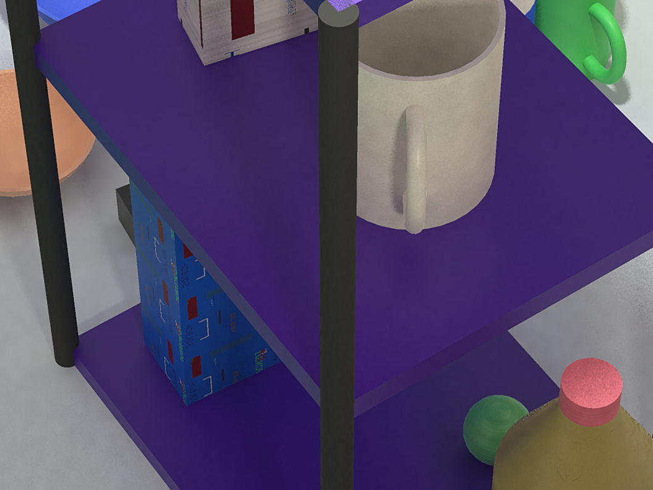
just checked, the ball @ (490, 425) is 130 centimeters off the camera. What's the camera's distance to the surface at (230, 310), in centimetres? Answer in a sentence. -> Relative to the camera, the surface at (230, 310) sits at a depth of 131 centimeters.
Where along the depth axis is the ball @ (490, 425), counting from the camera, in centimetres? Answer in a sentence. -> The ball @ (490, 425) sits 130 centimeters from the camera.
